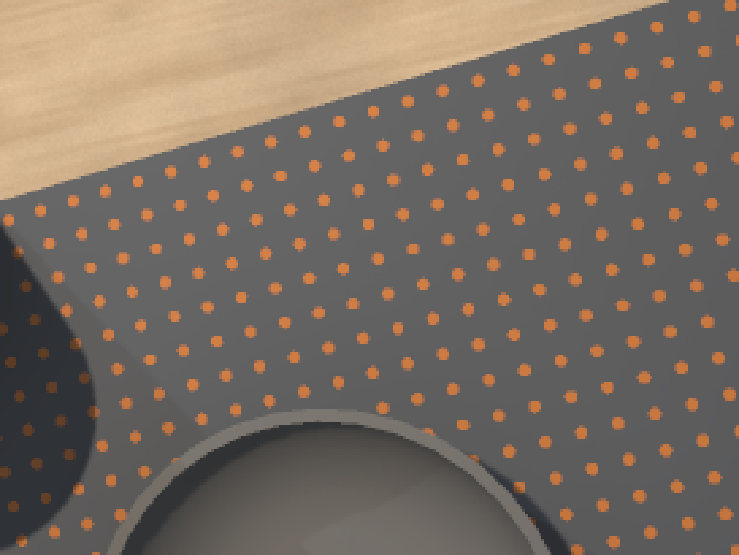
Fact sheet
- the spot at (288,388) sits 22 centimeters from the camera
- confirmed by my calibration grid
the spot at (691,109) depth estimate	22 centimeters
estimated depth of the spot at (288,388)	22 centimeters
